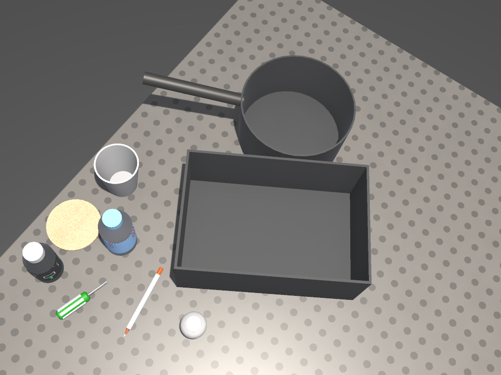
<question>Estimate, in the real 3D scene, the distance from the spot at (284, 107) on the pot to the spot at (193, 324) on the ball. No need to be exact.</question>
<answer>It comes to 45cm.</answer>
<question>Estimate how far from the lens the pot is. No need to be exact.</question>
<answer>Estimated at 113cm.</answer>
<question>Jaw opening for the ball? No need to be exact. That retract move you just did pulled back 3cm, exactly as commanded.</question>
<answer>Roughly 4cm.</answer>
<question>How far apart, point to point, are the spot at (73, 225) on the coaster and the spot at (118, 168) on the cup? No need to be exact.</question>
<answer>Close to 13cm.</answer>
